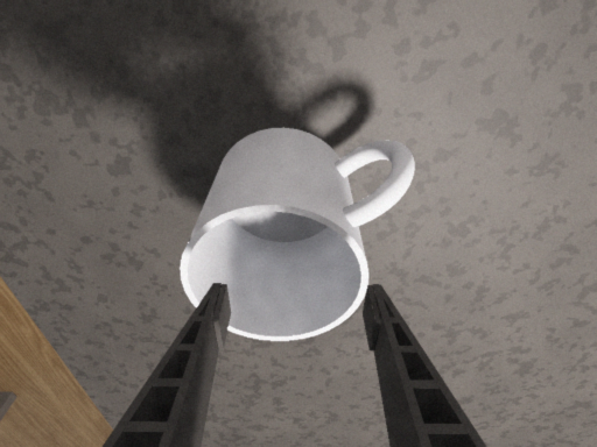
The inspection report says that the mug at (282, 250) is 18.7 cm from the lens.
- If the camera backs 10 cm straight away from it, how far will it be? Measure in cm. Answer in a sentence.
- That comes to 28.7 cm.
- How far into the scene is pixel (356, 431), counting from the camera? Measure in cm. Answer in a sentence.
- The camera sees pixel (356, 431) at a depth of 32.8 cm.
